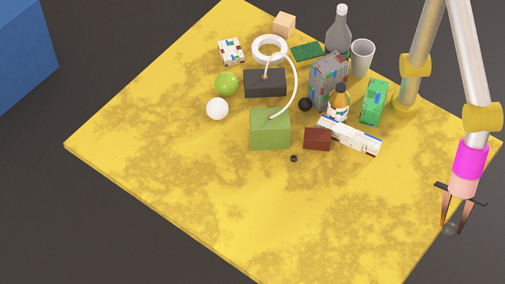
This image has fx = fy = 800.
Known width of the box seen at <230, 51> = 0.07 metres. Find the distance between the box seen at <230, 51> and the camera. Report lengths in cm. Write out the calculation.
Actual size ≈ 7.0 cm (from the question)
Opposite edges: (221, 55), (241, 48)
Size in the image = √((241 − 221)² + (55 − 48)²) = 21 px
Distance from the camera = focal length × actual size ÷ size in the image = 800 × 7.0 ÷ 21 = 266.7 cm
